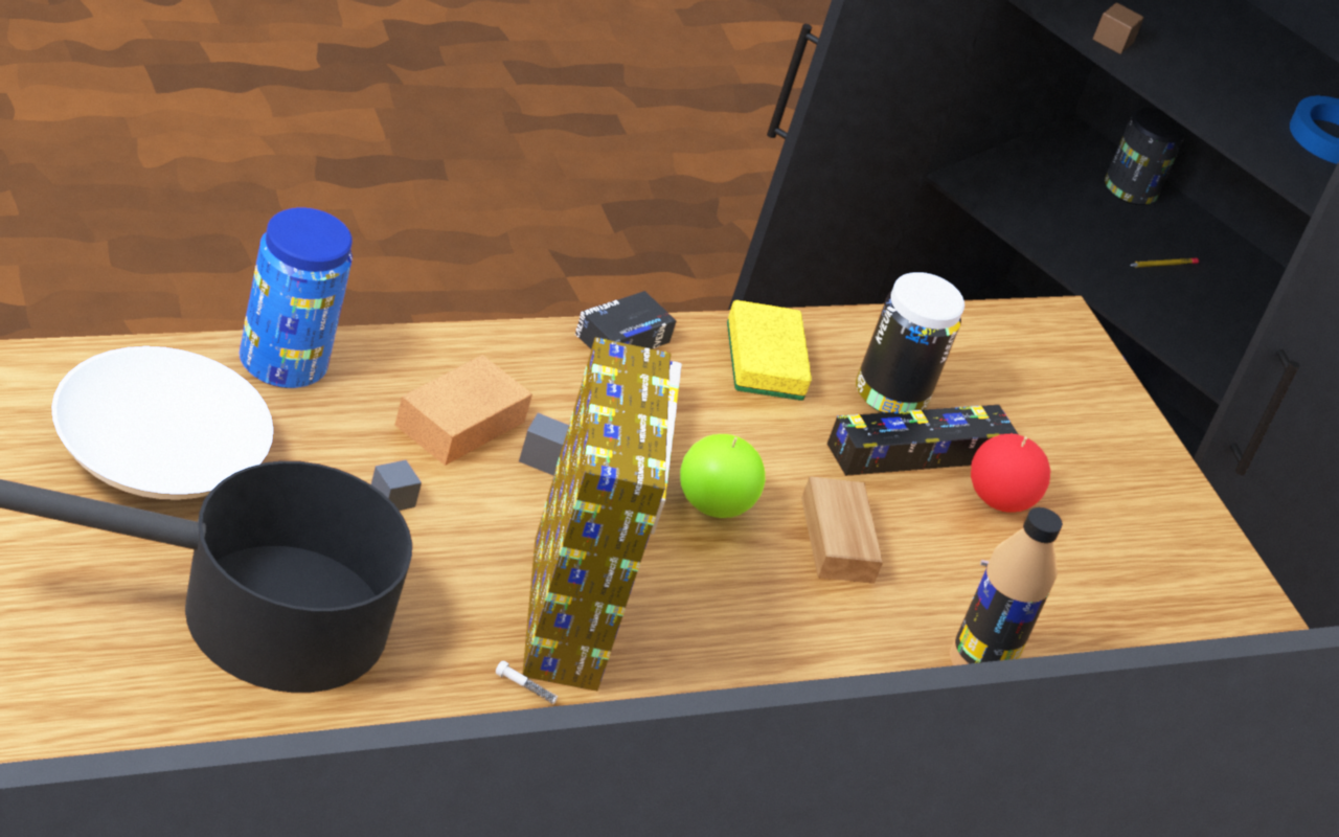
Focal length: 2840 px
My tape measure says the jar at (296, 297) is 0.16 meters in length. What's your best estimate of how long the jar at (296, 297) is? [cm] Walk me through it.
Actual size ≈ 16.0 cm (your figure)
No estimate is needed, so the answer is 16.0 cm.
